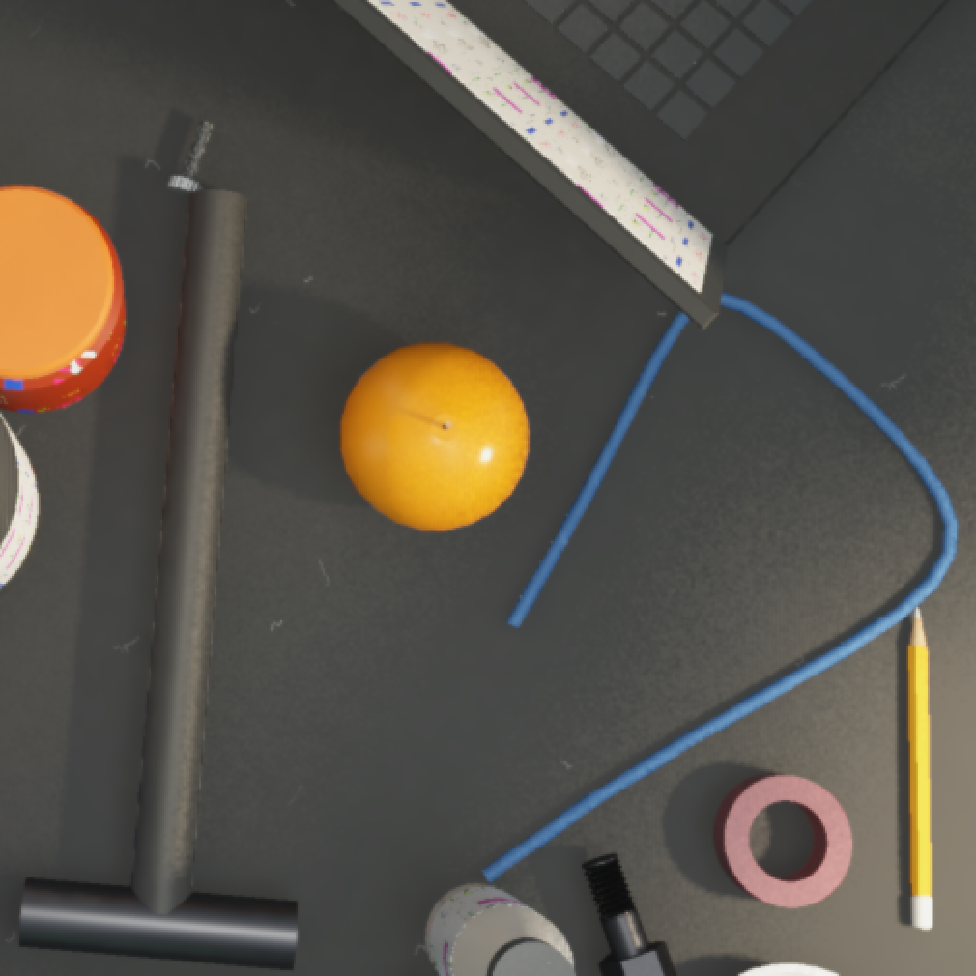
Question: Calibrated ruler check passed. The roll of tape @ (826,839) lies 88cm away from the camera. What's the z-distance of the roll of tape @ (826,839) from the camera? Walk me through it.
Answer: Depth ≈ 88.0 cm (given)
No estimate is needed, so the answer is 88.0 cm.
